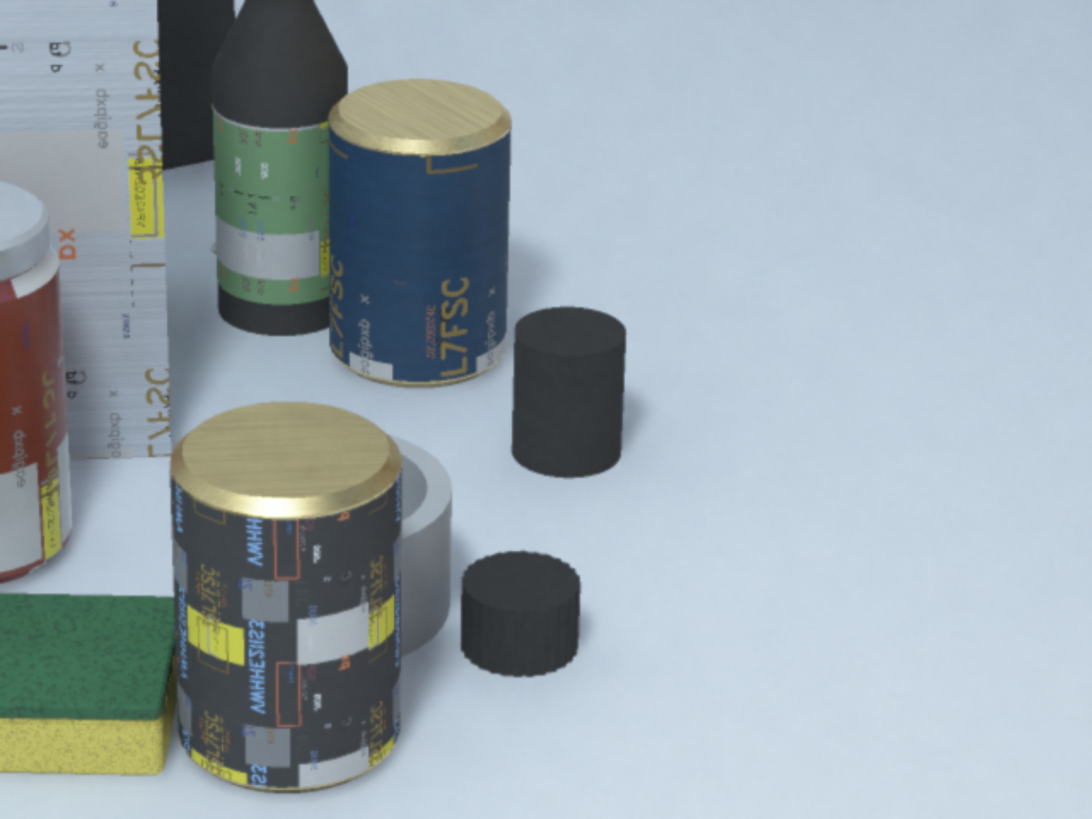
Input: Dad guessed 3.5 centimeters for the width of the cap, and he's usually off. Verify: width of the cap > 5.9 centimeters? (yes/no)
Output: No
